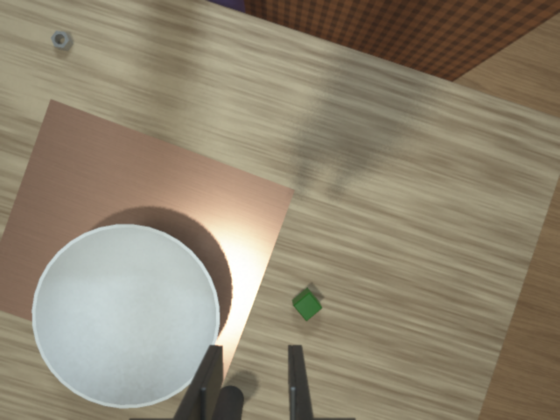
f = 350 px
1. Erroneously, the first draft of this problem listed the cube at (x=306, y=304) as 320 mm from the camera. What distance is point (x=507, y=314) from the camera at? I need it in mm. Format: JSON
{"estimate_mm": 379}
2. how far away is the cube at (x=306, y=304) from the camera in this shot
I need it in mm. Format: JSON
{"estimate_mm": 352}
